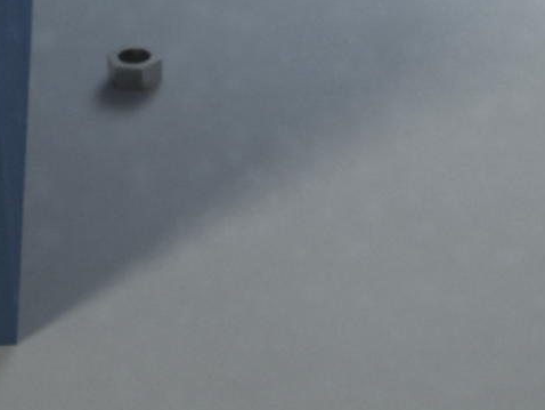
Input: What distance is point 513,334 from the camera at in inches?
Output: 17.1 inches.
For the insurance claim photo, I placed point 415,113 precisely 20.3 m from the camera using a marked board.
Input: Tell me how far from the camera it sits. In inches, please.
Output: That 20.3 m doesn't fit this picture. I'd estimate 20.3 inches.
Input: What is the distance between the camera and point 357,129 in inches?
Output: 20 inches.
